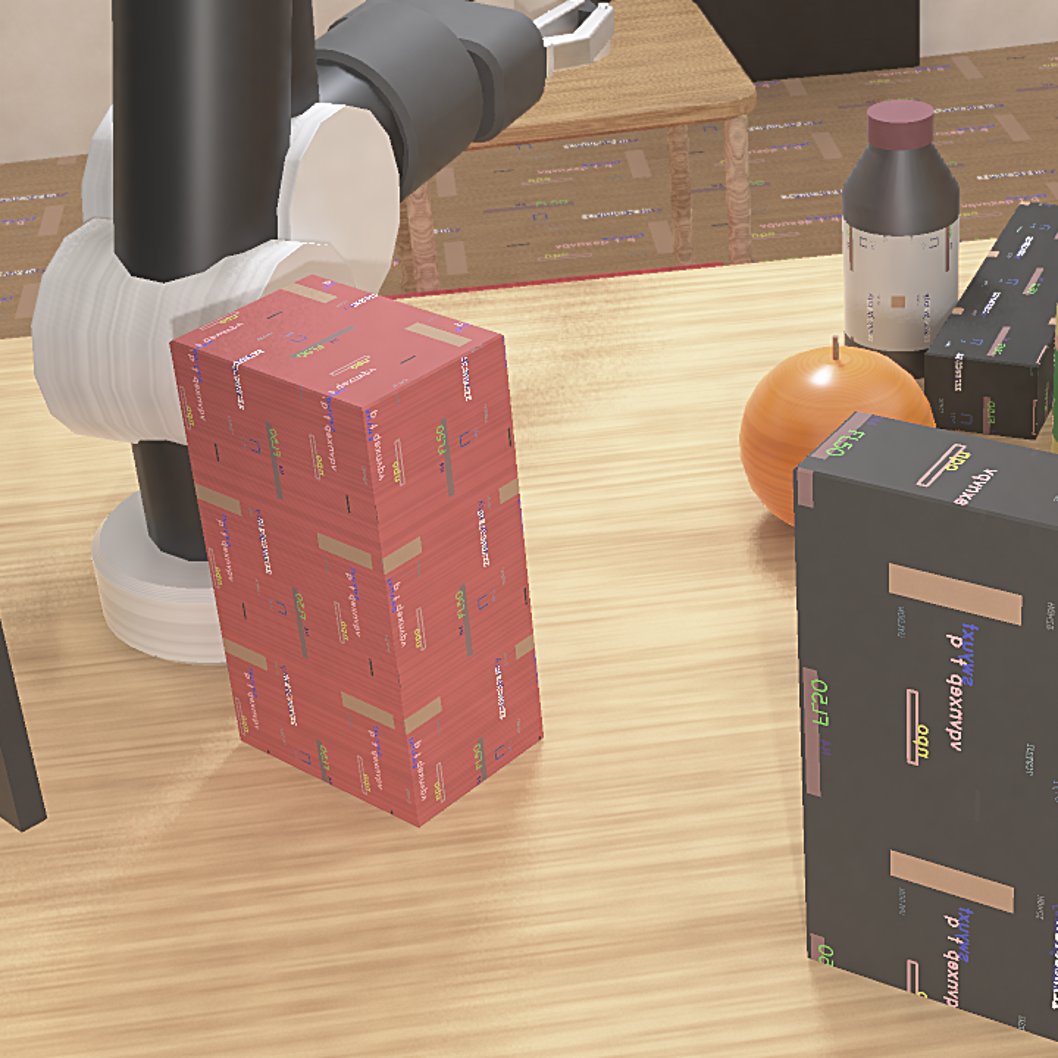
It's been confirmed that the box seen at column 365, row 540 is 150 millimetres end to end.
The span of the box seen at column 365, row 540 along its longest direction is 150 millimetres.
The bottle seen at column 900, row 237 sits 817 millimetres from the camera.
